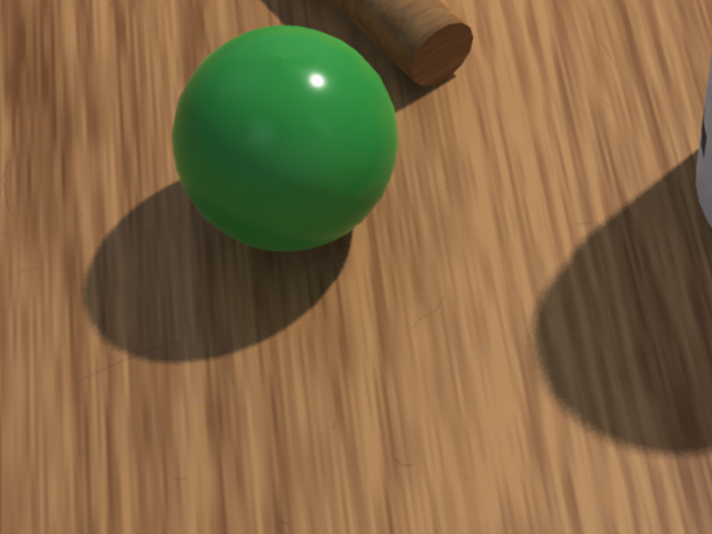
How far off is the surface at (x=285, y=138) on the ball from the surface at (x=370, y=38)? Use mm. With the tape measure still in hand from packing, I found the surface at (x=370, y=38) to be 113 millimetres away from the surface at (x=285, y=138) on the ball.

113 millimetres

